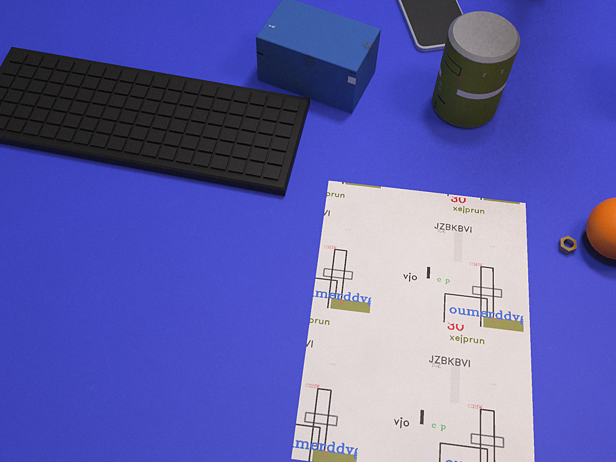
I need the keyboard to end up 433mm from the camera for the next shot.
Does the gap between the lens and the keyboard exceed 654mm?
yes
